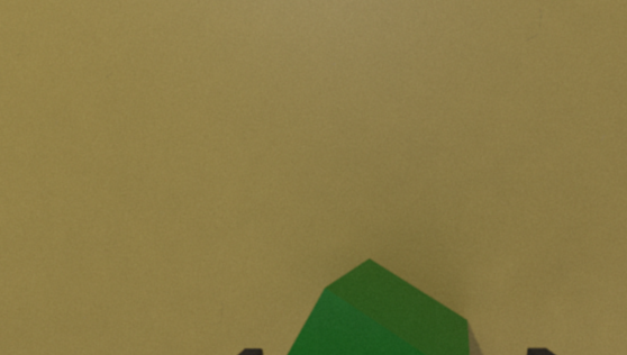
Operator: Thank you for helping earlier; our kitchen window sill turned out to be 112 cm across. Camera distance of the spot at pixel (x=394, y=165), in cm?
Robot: The depth is 15.8 cm.
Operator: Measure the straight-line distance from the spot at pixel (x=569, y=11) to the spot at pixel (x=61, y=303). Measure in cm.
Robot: About 27.8 cm, straight-line.
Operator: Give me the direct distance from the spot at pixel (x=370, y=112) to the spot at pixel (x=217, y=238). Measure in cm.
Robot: Estimated: 9.3 cm.
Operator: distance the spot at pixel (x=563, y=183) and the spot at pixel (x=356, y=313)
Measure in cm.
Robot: ~9.5 cm
